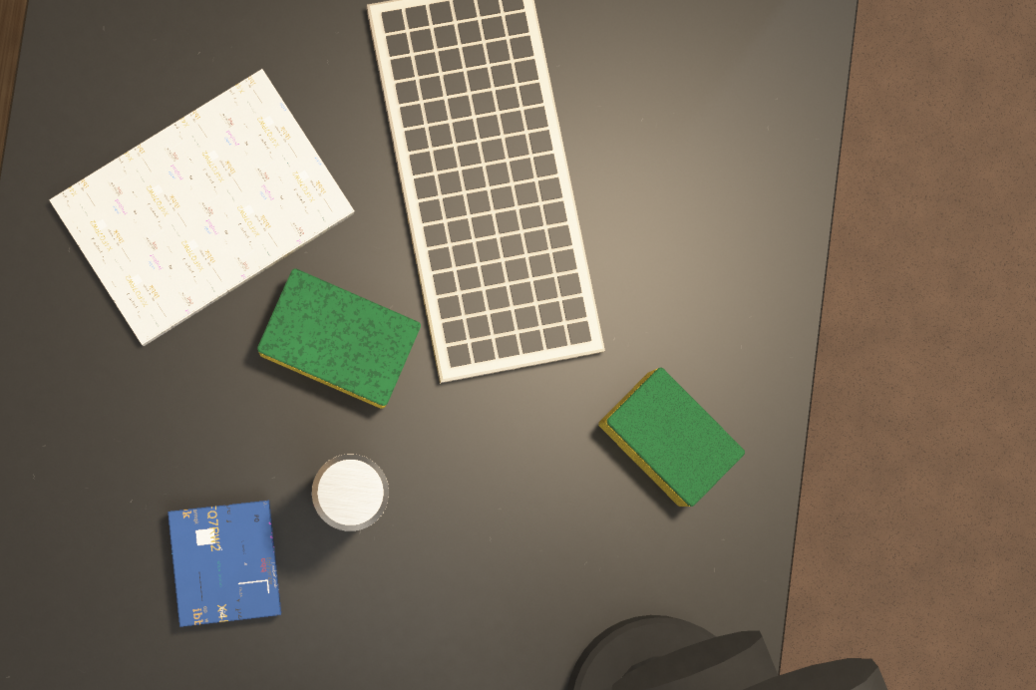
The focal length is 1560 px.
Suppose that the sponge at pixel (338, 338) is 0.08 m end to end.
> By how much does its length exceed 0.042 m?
0.038 m
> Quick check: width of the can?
0.039 m
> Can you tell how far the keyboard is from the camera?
0.916 m
